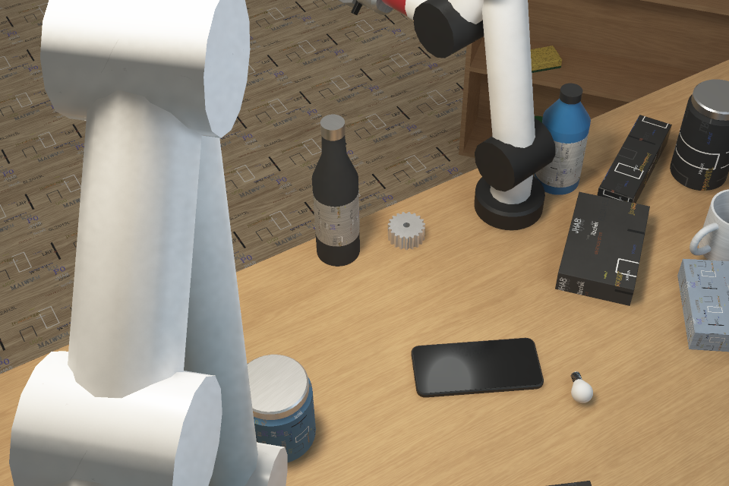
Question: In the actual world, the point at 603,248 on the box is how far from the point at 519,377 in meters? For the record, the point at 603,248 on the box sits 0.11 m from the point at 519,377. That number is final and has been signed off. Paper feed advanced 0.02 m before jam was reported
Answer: 0.11

